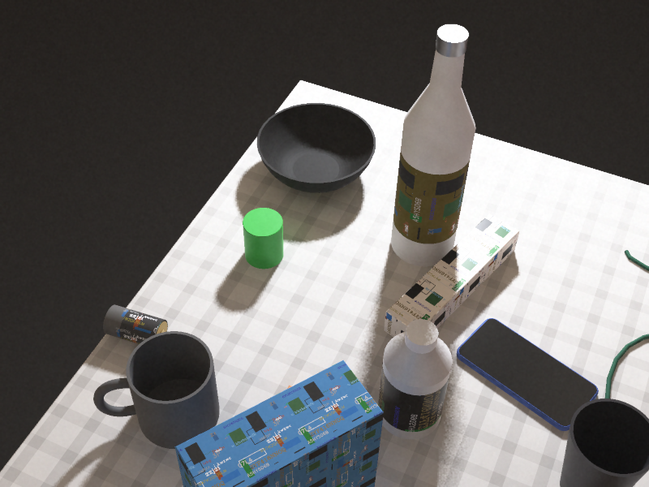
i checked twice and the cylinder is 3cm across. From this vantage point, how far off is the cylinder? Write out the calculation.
True size = 3.0 cm (given)
Edges: (244, 238), (283, 237)
Size in the image = sqrt((283 - 244)^2 + (238 - 237)^2) = 39 px
Focal length: about 900 px
Distance from the camera = focal length * true size / size in the image = 900 * 3.0 / 39 = 69.2 cm
